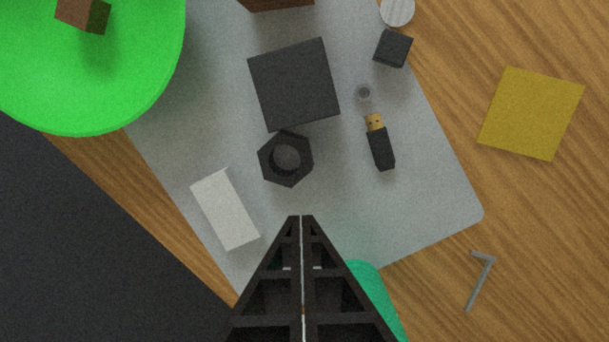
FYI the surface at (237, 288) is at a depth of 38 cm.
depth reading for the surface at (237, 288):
38 cm
